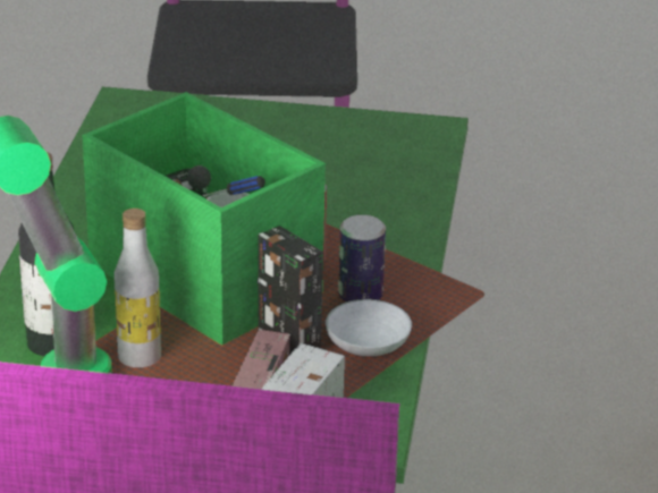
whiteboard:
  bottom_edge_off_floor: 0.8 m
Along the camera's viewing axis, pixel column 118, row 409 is 2.2 m out.
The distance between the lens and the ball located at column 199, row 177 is 2.8 m.
